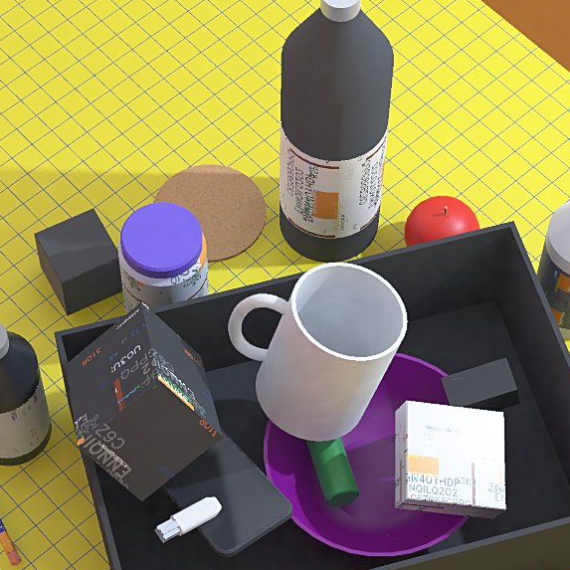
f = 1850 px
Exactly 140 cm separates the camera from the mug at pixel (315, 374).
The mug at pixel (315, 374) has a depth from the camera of 140 cm.
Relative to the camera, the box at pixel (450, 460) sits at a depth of 143 cm.
